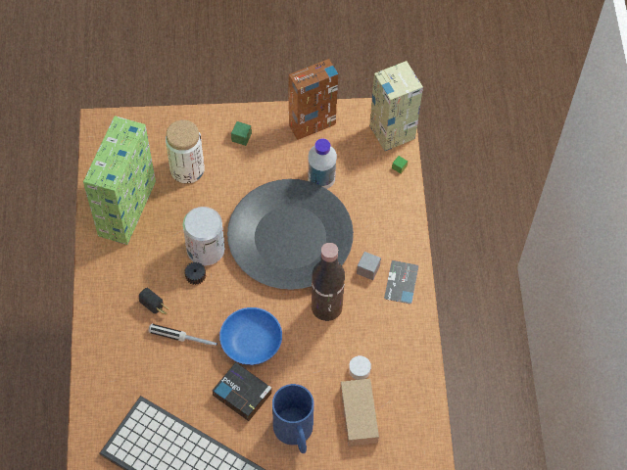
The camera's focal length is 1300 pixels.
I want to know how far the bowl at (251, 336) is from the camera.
about 2.46m

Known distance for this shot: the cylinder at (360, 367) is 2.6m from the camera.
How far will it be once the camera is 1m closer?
1.6m

